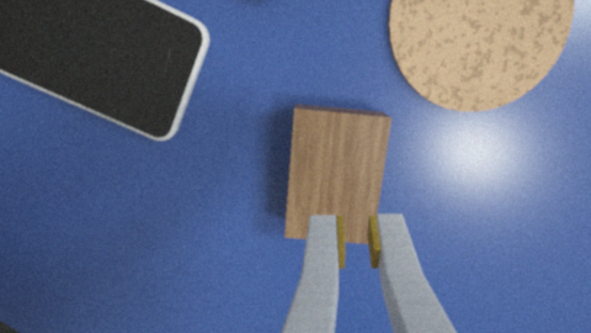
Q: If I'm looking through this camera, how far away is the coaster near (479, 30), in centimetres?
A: Its depth is about 21.3cm.
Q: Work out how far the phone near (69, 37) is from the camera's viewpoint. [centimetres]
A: Roughly 21.8cm.
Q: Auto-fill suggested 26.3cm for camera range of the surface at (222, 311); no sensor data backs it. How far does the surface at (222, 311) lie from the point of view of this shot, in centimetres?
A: 26.8cm, roughly.
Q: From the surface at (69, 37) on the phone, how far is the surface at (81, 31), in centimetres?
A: About 0.8cm.
